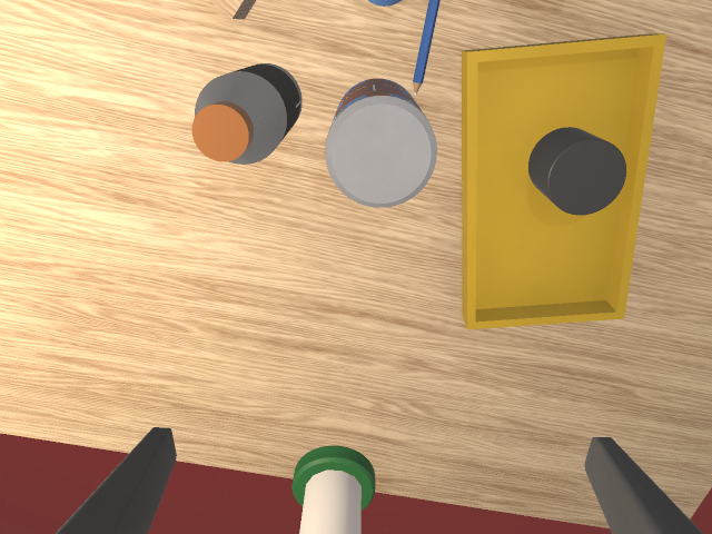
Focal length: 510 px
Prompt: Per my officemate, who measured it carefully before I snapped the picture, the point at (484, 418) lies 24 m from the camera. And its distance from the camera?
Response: Roughly 0.533 m. The 24 m figure must have the wrong number or unit.

